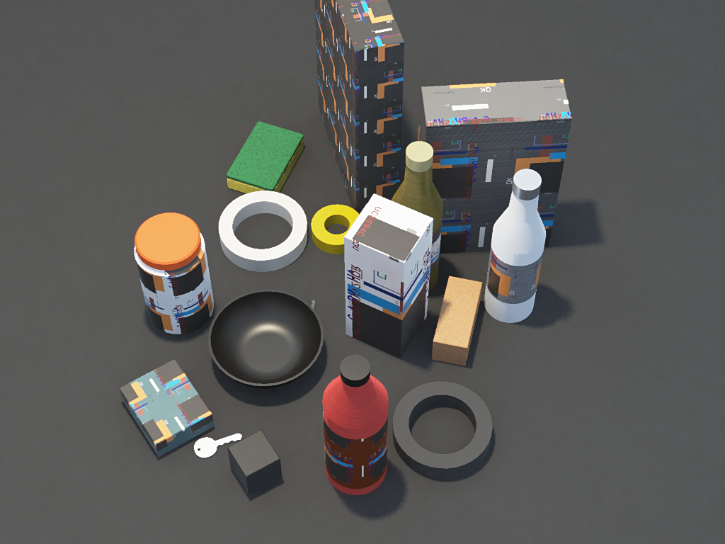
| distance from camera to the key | 1.52 m |
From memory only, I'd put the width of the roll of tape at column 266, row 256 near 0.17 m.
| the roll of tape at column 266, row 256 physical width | 0.11 m |
